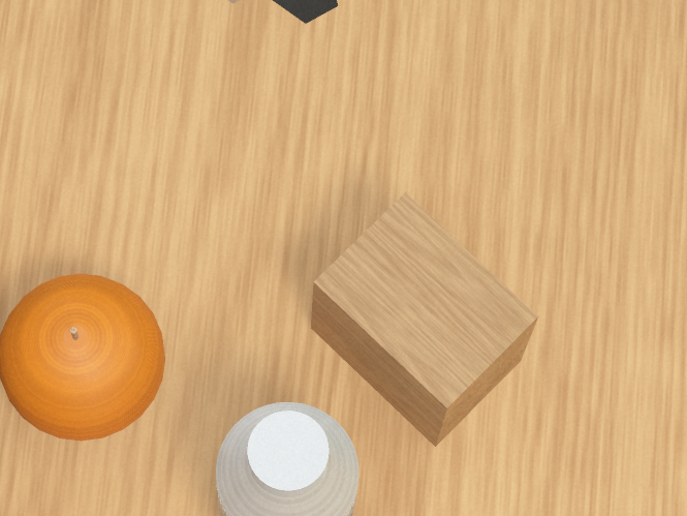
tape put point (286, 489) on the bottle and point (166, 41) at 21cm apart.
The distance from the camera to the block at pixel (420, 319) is 76cm.
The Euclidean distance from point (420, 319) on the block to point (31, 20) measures 19cm.
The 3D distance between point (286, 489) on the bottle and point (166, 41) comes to 21cm.
